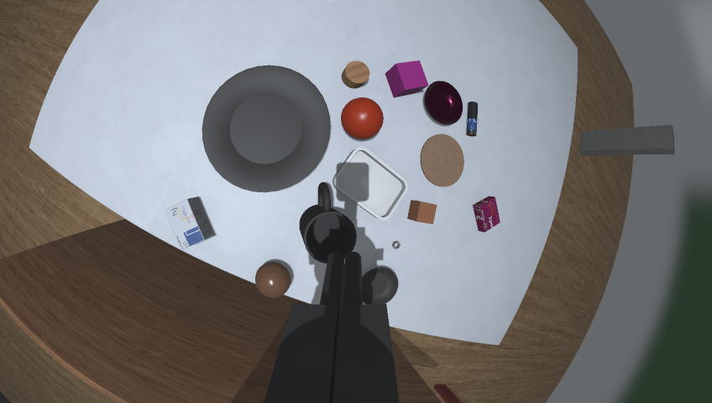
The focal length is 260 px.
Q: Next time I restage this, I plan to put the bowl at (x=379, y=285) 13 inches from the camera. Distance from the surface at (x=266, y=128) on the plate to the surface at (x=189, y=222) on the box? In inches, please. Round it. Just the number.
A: 7
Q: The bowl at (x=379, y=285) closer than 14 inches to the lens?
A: No
